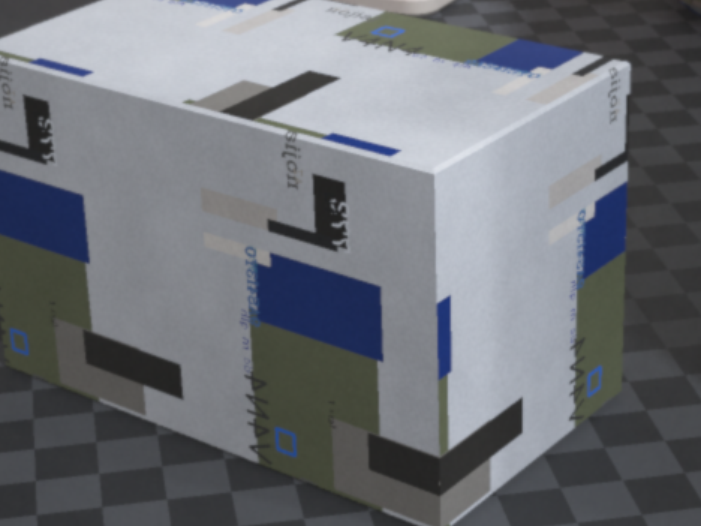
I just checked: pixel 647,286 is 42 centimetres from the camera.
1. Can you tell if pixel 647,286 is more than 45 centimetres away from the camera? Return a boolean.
False
